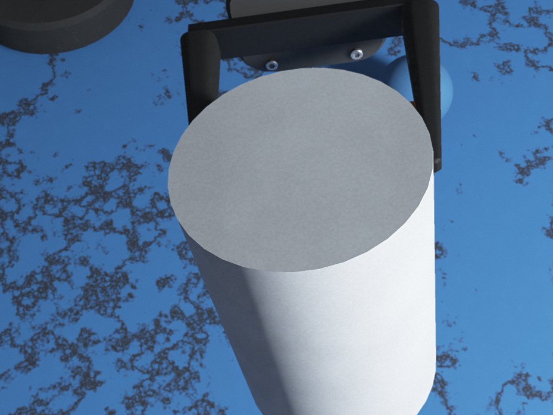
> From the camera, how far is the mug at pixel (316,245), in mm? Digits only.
182
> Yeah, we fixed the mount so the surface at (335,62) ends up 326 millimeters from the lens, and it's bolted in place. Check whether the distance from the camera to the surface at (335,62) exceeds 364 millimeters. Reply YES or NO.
NO
